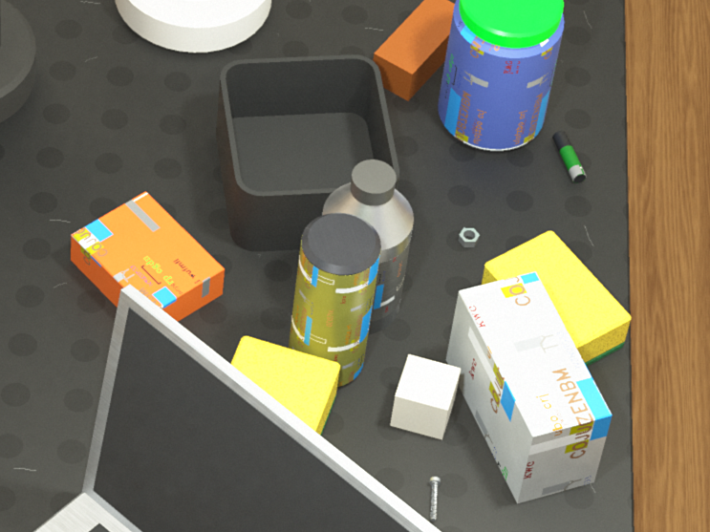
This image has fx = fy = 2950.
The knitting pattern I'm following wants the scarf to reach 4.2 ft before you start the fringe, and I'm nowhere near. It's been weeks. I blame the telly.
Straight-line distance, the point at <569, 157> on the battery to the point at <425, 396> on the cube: 0.9 ft.
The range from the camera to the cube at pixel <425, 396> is 6.5 ft.
